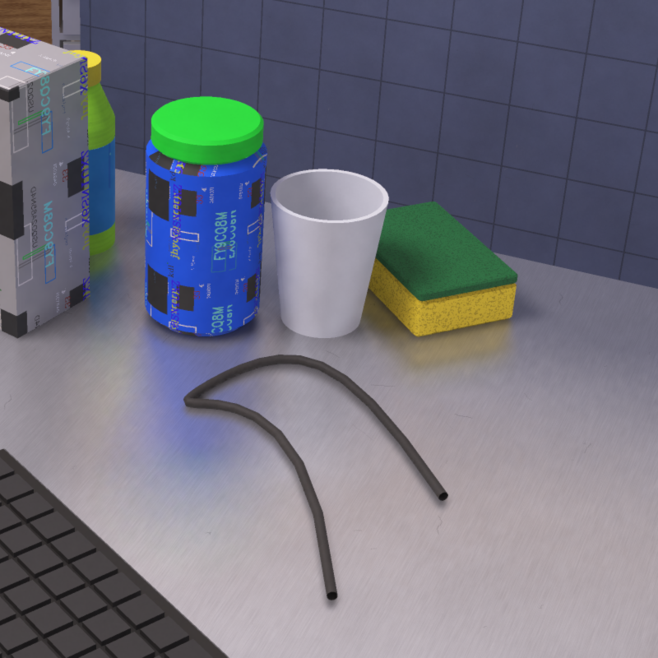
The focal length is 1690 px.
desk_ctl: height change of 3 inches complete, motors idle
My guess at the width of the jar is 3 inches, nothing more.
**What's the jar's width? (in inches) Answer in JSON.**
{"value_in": 2.7}

